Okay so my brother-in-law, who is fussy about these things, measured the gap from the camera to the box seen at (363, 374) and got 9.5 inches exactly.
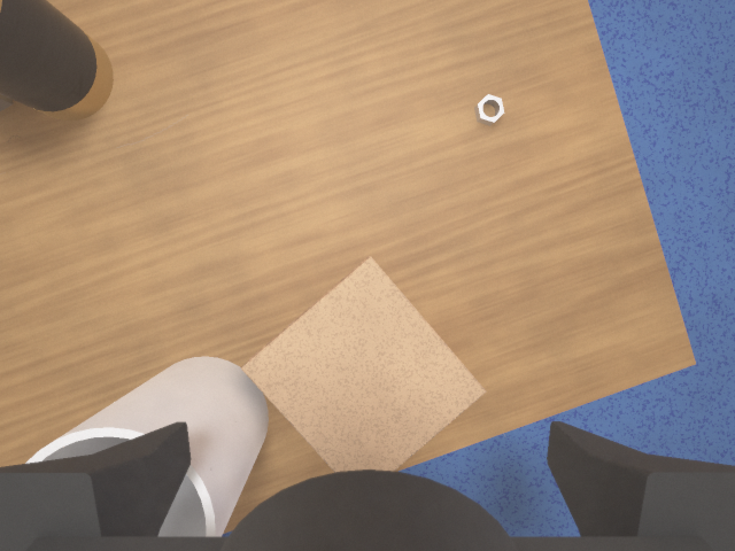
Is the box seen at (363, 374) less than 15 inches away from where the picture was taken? yes
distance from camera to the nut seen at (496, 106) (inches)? 10.2 inches
